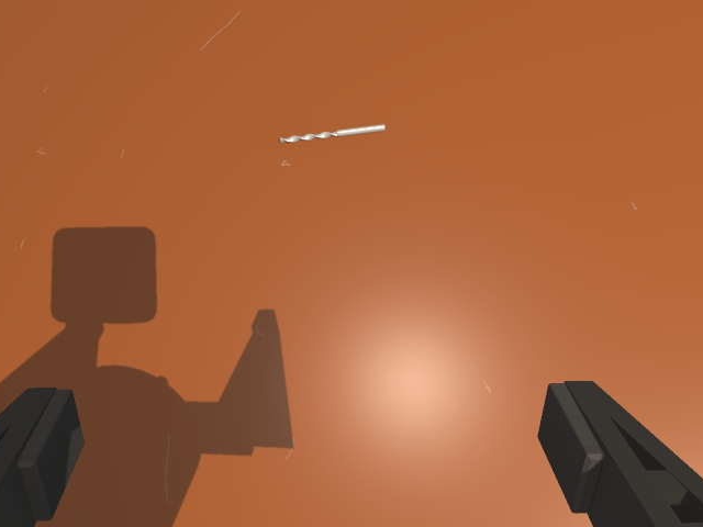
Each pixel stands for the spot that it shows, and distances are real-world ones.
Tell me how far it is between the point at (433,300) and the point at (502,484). 8.1 cm
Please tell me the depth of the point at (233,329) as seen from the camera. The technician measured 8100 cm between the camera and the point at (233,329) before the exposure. That 8100 cm doesn't fit this picture. I'd estimate 29.3 cm.
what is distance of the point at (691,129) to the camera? 29.4 cm
